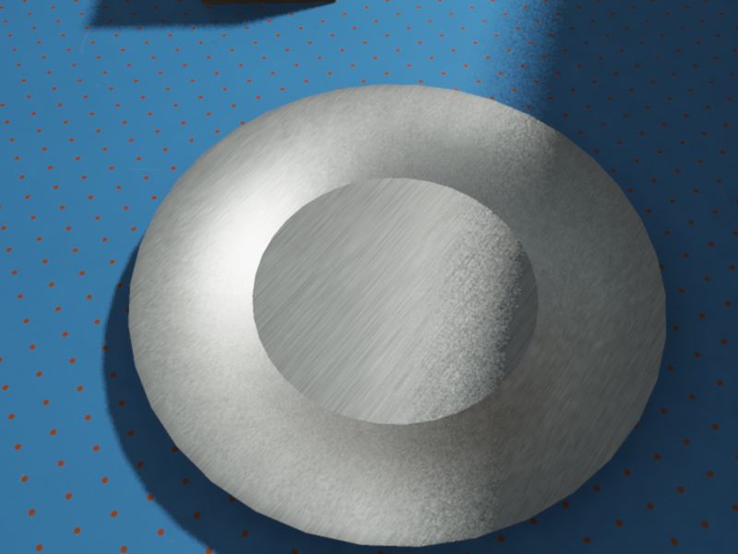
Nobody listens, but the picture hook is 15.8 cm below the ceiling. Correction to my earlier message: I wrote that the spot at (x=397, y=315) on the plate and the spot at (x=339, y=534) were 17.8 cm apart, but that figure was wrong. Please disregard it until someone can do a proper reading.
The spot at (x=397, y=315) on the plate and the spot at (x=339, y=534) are 7 cm apart.
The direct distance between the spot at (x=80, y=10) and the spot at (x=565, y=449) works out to 26.6 cm.
